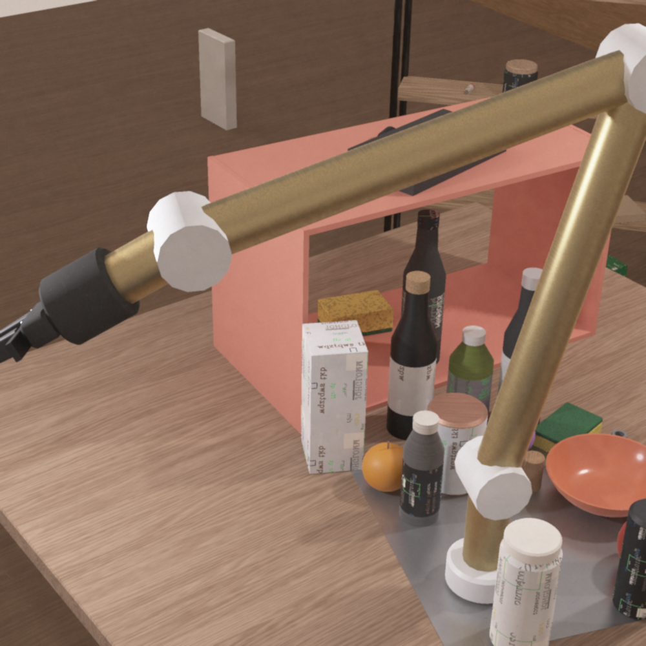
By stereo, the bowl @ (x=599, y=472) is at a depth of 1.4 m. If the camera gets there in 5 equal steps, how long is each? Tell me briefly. That would be 0.28 m.
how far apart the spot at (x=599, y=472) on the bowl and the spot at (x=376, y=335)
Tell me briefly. It comes to 0.38 m.
